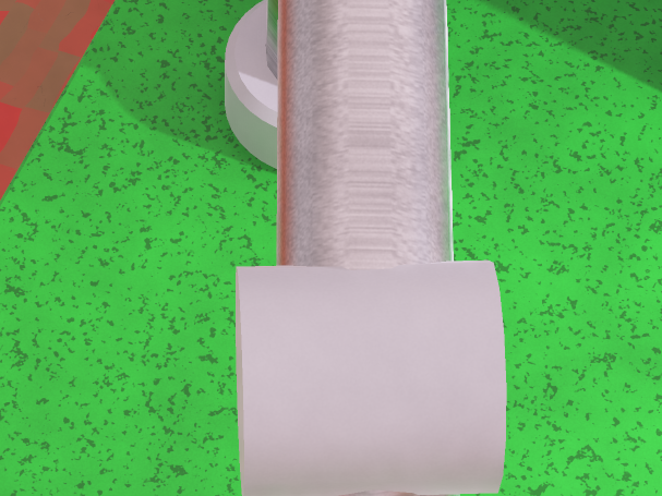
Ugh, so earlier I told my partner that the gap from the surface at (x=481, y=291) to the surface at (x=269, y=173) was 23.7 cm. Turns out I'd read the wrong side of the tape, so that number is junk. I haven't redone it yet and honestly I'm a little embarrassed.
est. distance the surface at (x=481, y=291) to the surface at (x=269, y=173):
49.2 cm
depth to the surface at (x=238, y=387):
80.7 cm
